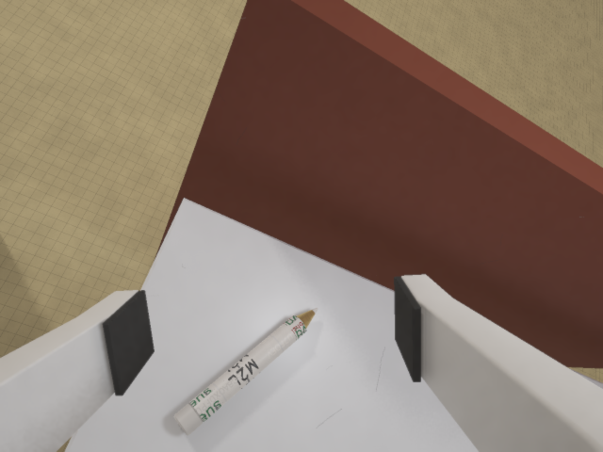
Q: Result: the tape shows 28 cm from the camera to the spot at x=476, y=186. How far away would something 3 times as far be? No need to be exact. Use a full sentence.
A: Going by the figure you gave, it's 84 cm.
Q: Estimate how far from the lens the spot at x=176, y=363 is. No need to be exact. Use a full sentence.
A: The distance between the lens and the spot at x=176, y=363 is 28 cm.
